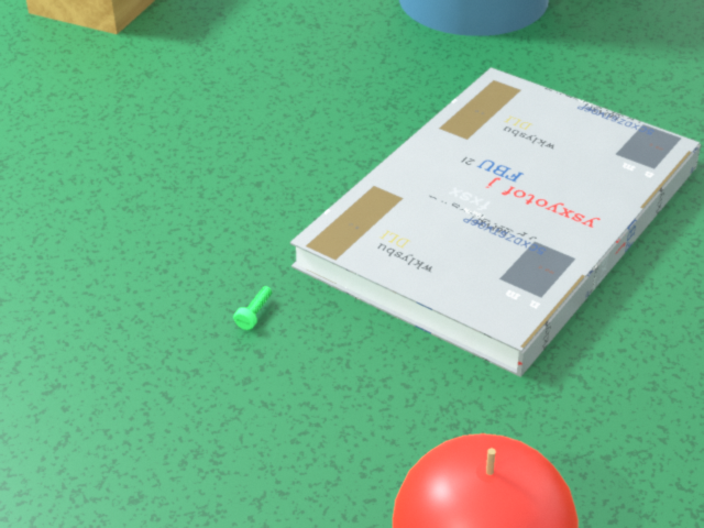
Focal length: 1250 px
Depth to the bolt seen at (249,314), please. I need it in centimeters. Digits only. 52.7
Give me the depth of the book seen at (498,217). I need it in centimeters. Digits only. 56.4
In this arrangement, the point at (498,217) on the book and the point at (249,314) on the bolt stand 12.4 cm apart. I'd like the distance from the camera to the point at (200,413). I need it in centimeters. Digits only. 50.2
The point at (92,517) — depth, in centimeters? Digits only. 46.4
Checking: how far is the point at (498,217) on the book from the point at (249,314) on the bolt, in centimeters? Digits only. 12.4
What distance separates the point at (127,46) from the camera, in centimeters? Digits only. 71.1
